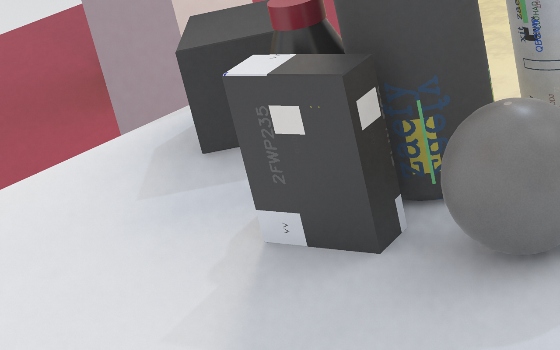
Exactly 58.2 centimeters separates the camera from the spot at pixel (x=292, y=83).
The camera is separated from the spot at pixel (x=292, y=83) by 58.2 centimeters.
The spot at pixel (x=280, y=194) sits 61.8 centimeters from the camera.
